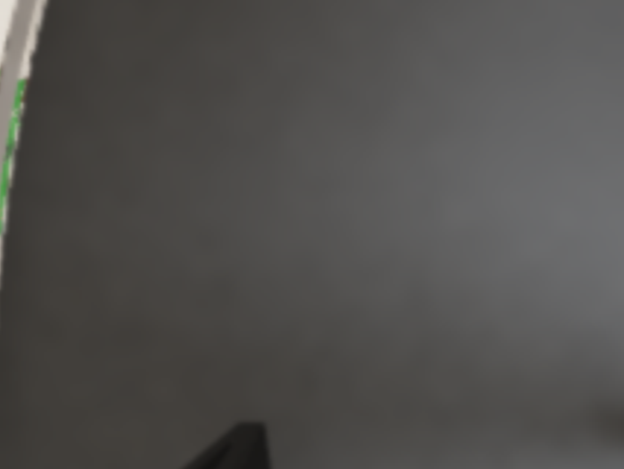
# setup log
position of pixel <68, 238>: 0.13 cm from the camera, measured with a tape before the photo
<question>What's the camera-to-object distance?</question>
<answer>Roughly 0.129 m. The 0.13 cm figure must have the wrong number or unit.</answer>
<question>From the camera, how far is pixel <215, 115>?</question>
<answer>0.123 m</answer>
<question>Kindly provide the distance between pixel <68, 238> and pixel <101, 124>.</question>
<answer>0.02 m</answer>
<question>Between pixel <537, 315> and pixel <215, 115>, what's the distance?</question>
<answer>0.062 m</answer>
